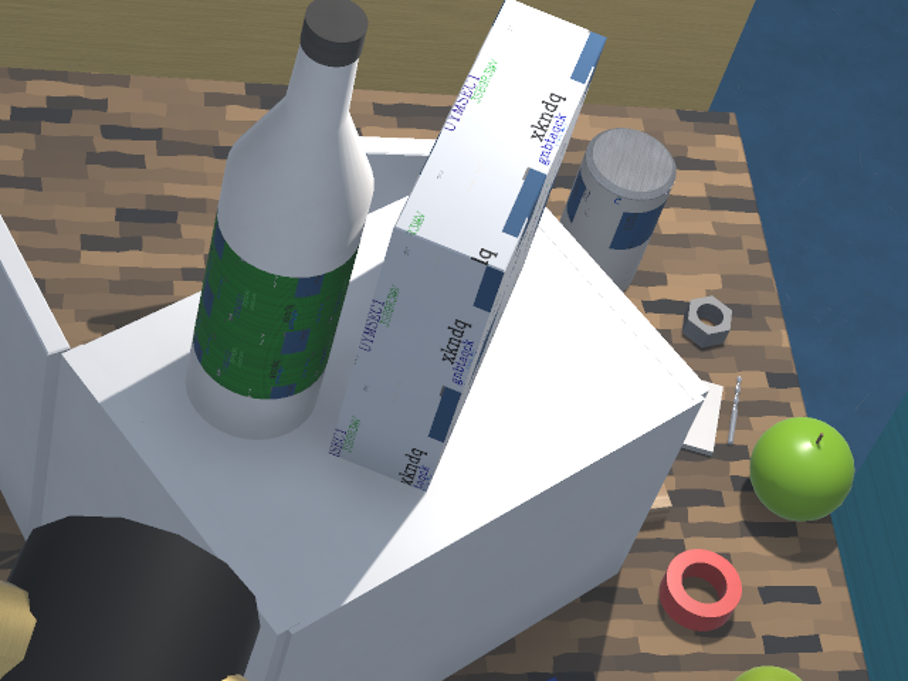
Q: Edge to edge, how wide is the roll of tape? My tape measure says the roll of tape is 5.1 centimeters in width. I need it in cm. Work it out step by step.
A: Physical size ≈ 5.1 cm, as given
No estimate is needed, so the answer is 5.1 cm.
